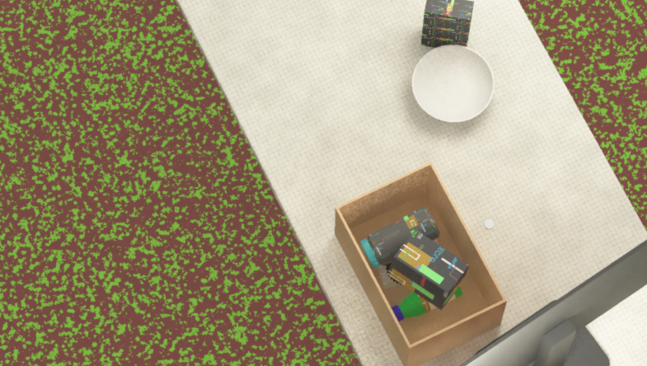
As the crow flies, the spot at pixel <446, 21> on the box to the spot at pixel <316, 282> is 1.1 m.
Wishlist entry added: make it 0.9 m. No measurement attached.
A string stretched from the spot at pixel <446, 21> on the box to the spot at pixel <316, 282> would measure 1.1 m.
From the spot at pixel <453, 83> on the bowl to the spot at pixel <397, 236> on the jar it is 0.4 m.
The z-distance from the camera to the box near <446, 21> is 4.7 m.
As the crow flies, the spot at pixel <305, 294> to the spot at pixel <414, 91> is 1 m.
